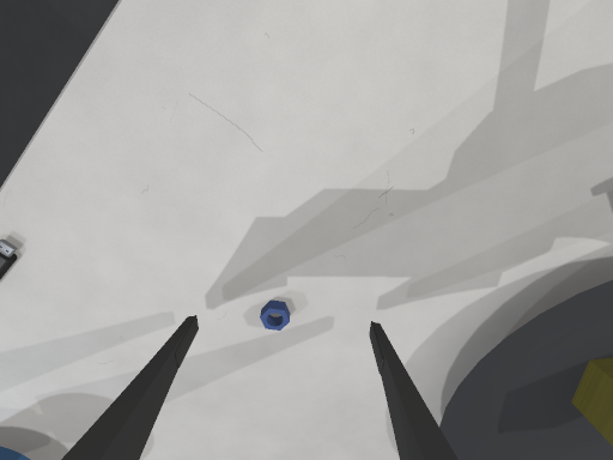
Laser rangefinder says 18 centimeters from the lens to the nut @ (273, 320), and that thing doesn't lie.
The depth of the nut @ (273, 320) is 18 centimeters.
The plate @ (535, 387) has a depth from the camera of 21.2 centimeters.
